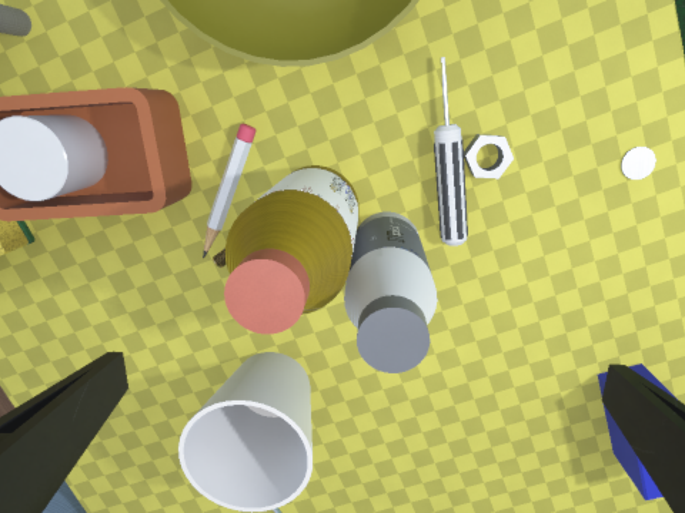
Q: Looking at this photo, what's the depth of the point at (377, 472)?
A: ~0.391 meters.
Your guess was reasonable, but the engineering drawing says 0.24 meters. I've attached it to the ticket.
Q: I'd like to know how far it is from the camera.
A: 0.24 meters.
